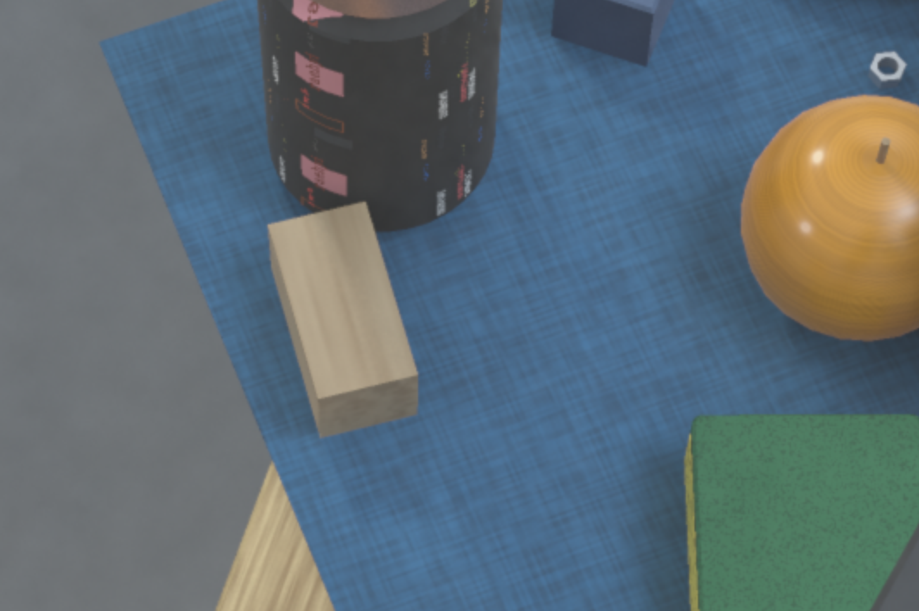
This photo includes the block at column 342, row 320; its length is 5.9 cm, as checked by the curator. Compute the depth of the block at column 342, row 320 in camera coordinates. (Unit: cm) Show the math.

True span = 5.9 cm (as stated)
Opposite edges: (314, 215), (374, 424)
Apparent span = sqrt((374 - 314)^2 + (424 - 215)^2) = 217 px
Focal length ≈ 3060 px
Distance from the camera = focal length * true span / apparent span = 3060 * 5.9 / 217 = 83.2 cm
